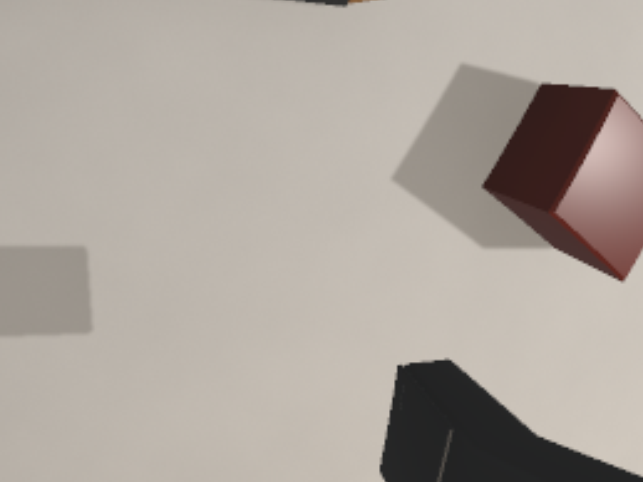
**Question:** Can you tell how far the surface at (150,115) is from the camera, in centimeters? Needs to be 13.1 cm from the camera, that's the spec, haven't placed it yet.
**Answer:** I'd say 13.7 cm.

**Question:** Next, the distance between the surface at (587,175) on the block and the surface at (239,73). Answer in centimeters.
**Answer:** 8.2 cm

